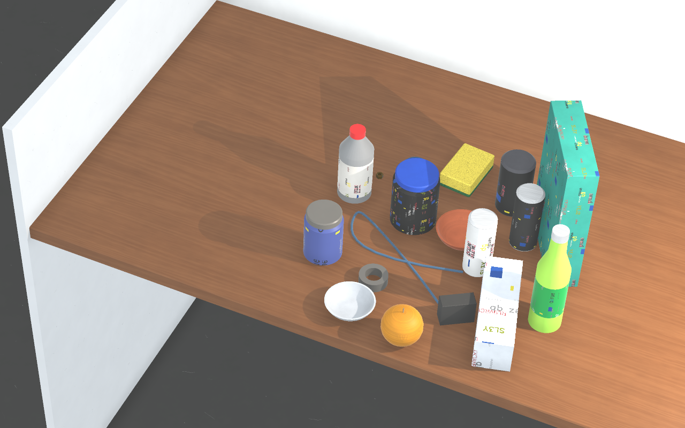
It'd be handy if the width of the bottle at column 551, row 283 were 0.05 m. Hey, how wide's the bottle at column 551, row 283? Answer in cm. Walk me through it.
Depth ≈ 285.1 cm
Edge pixels: (535, 275), (568, 281)
Size in the image = √((568 − 535)² + (281 − 275)²) = 34 px
Focal length ≈ 1640 px
Actual size = depth × size in the image ÷ focal length = 285.1 × 34 ÷ 1640 = 5.9 cm
